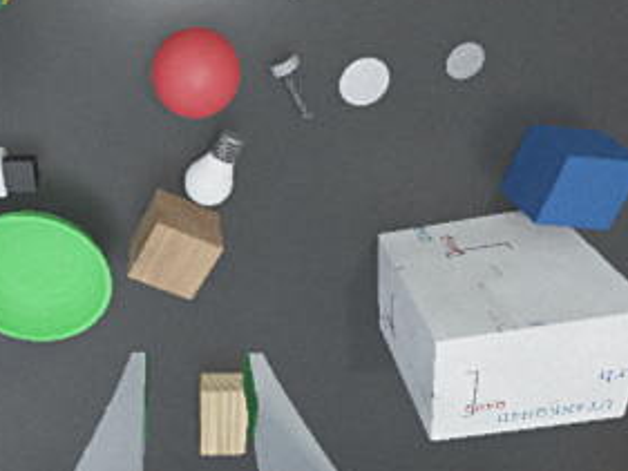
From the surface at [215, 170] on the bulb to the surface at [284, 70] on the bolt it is 0.06 m.
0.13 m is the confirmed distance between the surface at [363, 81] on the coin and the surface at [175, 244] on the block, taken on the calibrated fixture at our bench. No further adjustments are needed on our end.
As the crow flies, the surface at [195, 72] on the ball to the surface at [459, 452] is 0.4 m.
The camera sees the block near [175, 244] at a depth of 0.32 m.
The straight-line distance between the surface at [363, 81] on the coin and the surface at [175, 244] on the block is 0.13 m.
